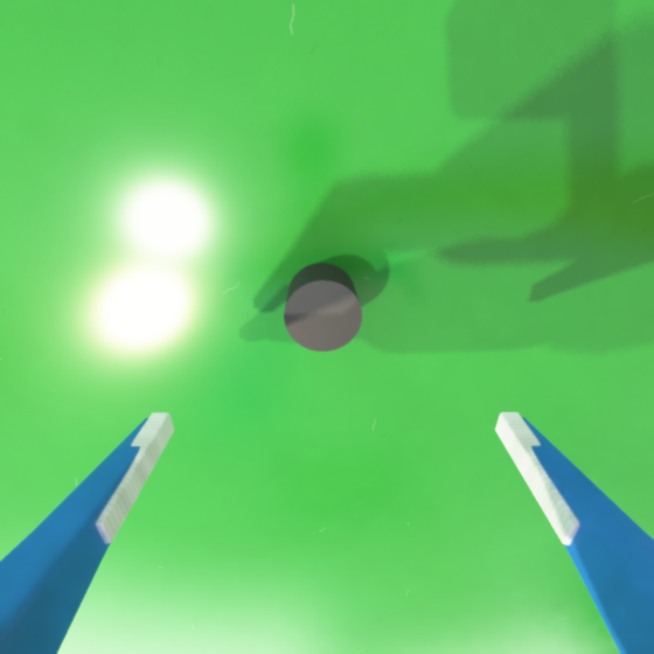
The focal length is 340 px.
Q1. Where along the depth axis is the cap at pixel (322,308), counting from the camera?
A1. 4.6 inches

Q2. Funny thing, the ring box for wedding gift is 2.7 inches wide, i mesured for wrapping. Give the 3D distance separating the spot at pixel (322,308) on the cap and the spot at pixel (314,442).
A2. 3.4 inches

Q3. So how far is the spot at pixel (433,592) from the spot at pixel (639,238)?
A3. 10 inches

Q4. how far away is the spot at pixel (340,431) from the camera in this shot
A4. 6.7 inches

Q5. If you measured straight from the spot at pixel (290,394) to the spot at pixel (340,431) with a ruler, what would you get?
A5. 1.3 inches

